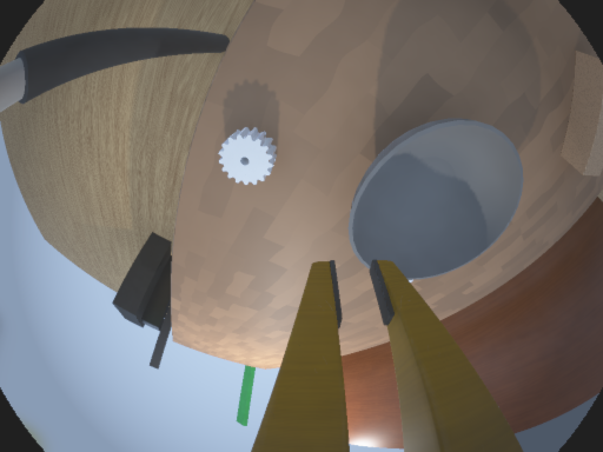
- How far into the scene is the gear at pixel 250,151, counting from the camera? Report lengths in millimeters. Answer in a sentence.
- Along the camera's viewing axis, the gear at pixel 250,151 is 149 mm out.
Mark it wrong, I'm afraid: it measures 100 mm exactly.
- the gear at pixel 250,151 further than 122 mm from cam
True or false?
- false
